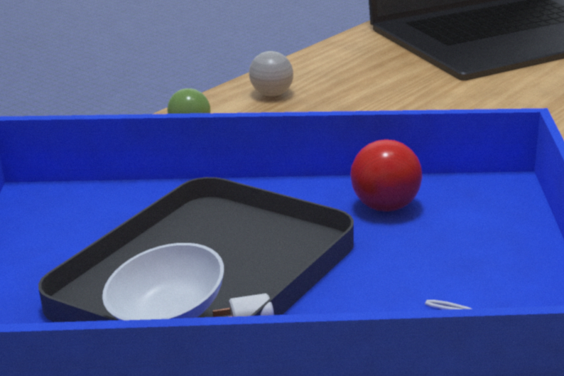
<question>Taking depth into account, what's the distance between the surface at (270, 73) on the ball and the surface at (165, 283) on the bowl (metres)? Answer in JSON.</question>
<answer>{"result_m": 0.489}</answer>
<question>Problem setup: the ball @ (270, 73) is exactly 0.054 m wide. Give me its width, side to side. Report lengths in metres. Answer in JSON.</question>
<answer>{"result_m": 0.054}</answer>
